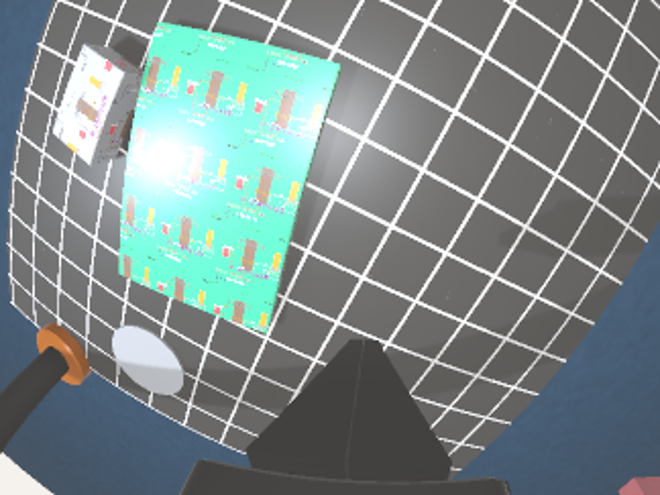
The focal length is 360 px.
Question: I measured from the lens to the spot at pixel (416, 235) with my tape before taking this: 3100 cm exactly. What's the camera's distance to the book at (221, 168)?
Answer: About 27.1 cm

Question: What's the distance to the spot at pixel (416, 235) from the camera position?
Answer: It looks closer to 28.9 cm, so I'd double-check that 3100 cm.

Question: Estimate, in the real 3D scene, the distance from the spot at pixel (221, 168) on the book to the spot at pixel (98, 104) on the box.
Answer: About 12.1 cm

